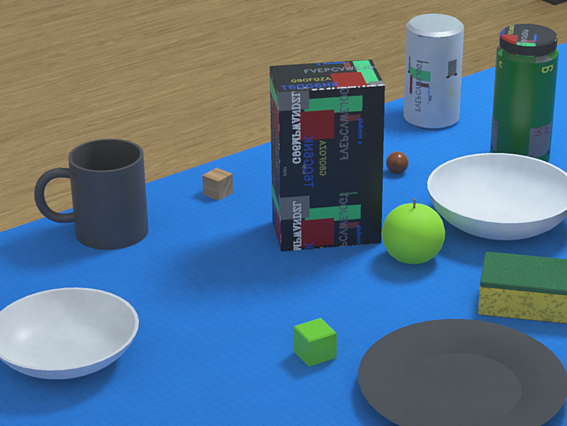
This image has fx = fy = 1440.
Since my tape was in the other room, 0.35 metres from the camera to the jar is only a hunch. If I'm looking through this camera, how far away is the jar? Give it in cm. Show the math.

Real span: about 14.2 cm
Edge pixels: (518, 154), (530, 23)
Span in pixels = sqrt((530 - 518)^2 + (154 - 23)^2) = 132 px
Distance from the camera = focal length * real span / span in pixels = 1440 * 14.2 / 132 = 154.9 cm
